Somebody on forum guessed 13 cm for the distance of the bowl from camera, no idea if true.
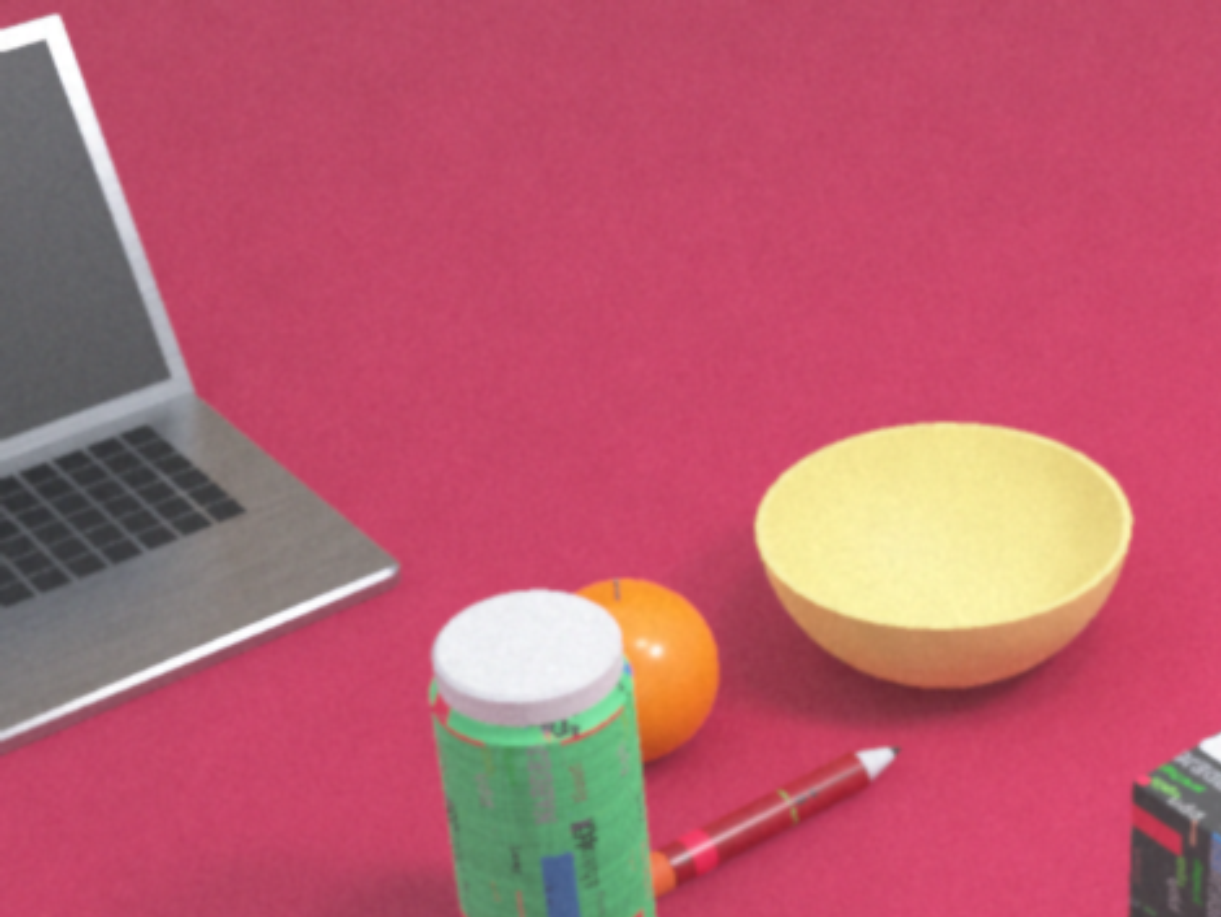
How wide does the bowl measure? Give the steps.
Depth ≈ 130.2 cm
Endpoints: (762, 555), (1123, 555)
Apparent size = 1123 - 762 = 361 px
Focal length ≈ 2840 px
True size = depth × apparent size / focal length = 130.2 × 361 / 2840 = 16.6 cm
